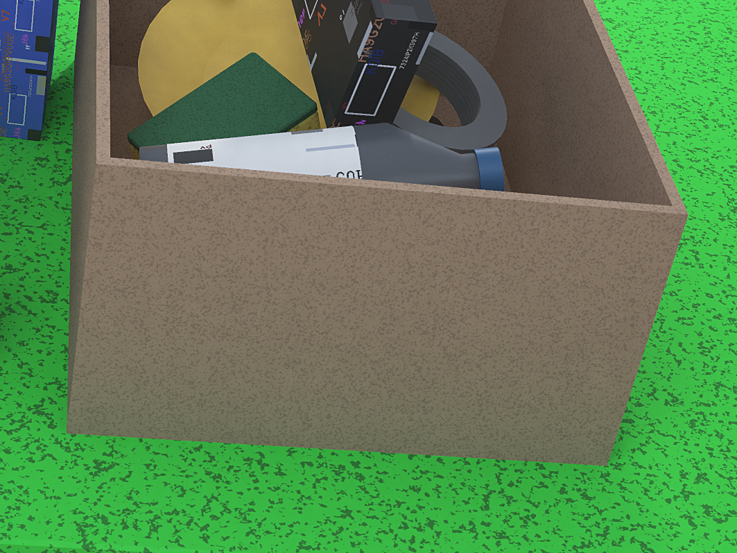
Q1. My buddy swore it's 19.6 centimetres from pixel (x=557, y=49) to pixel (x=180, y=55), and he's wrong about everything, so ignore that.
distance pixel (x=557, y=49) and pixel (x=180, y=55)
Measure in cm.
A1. 23.9 centimetres

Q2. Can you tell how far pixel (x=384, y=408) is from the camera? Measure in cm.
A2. 102.6 centimetres

